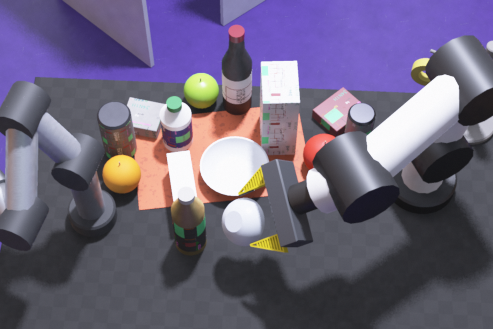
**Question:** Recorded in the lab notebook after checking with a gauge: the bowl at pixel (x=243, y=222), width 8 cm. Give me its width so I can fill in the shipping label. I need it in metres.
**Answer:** 0.08

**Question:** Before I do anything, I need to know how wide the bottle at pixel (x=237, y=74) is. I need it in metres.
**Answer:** 0.06

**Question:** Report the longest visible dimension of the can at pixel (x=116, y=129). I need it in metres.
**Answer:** 0.11

